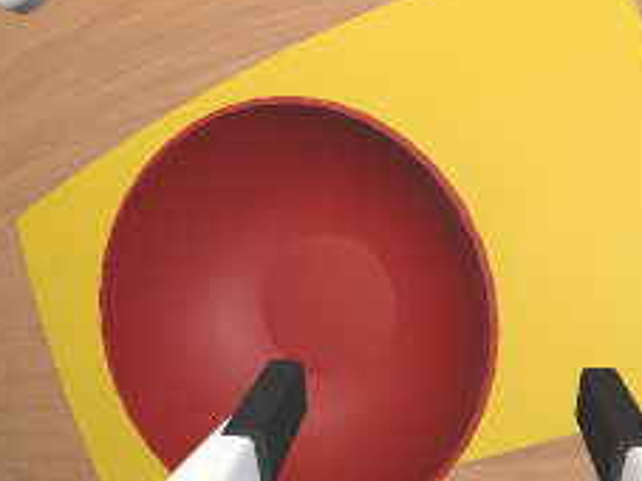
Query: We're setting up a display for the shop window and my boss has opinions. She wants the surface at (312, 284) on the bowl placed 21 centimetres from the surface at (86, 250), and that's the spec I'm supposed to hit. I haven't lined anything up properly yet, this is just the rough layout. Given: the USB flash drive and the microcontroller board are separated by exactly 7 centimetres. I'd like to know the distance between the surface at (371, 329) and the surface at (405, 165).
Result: About 9 centimetres
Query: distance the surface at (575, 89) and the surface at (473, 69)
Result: About 5 centimetres
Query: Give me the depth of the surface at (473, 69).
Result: About 25 centimetres
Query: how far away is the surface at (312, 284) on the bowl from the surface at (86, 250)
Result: About 17 centimetres
